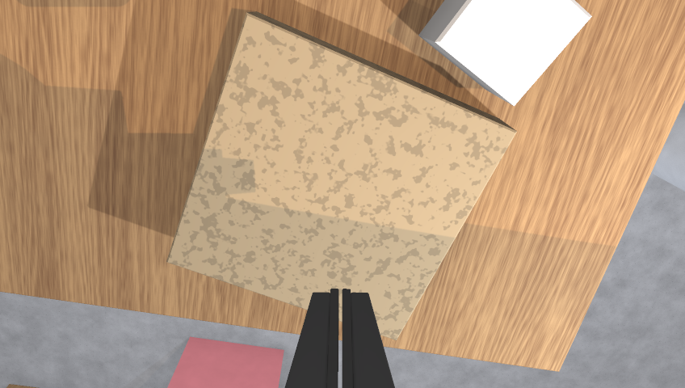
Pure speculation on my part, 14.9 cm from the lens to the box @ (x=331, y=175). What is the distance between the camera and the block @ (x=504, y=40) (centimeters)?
16.3
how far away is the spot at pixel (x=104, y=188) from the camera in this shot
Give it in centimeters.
22.4
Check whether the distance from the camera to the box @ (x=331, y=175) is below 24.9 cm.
Yes.
